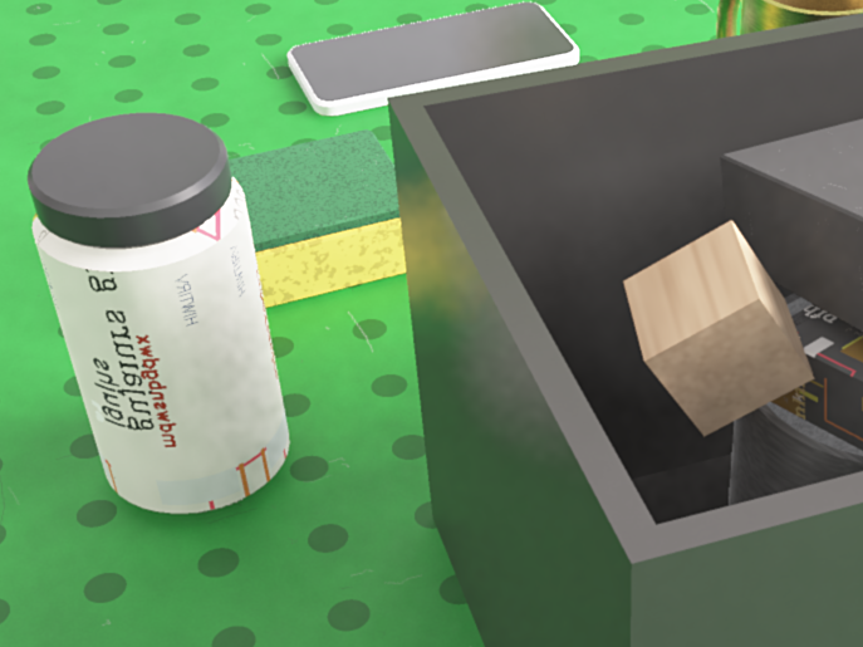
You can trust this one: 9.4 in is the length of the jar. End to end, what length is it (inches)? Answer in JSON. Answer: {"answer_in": 9.4}
